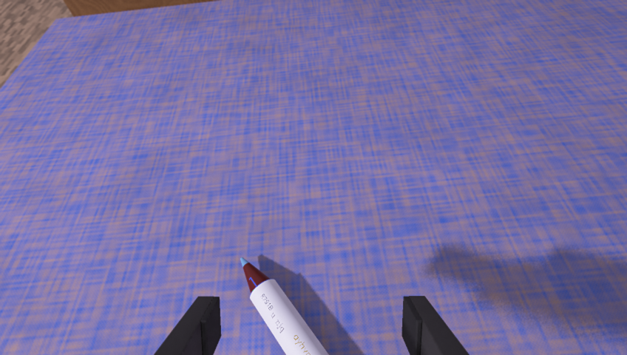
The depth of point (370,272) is 221 millimeters.
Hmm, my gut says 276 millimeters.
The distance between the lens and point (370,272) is 221 millimeters.
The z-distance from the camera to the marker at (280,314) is 191 millimeters.
